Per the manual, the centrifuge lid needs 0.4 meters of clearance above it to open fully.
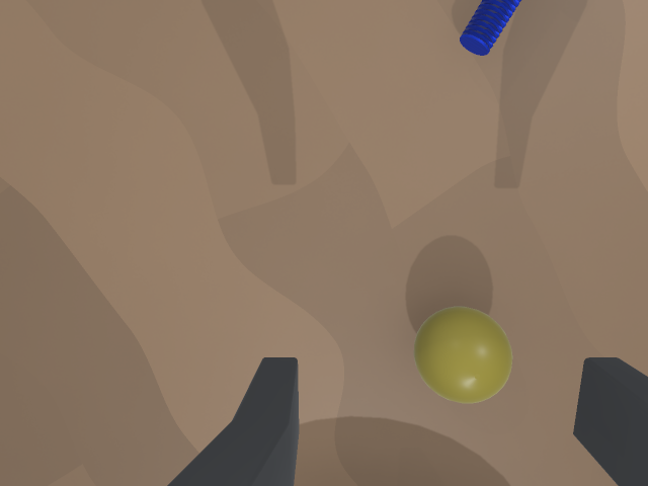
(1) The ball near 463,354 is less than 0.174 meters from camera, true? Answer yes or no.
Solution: yes
